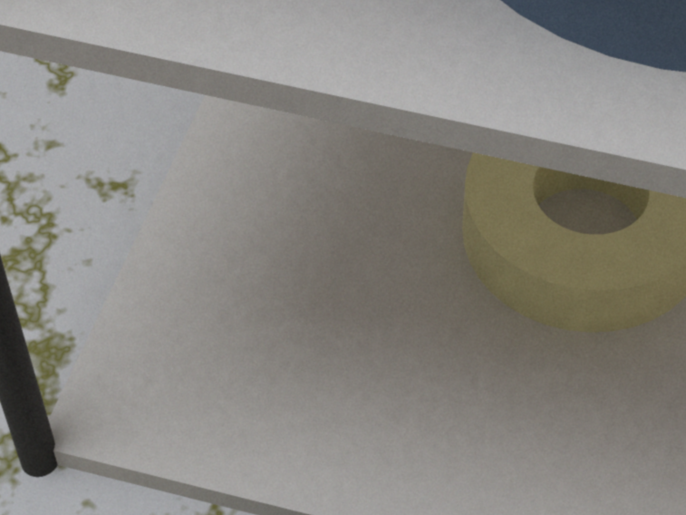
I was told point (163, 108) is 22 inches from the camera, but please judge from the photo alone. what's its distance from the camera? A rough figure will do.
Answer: about 20 inches
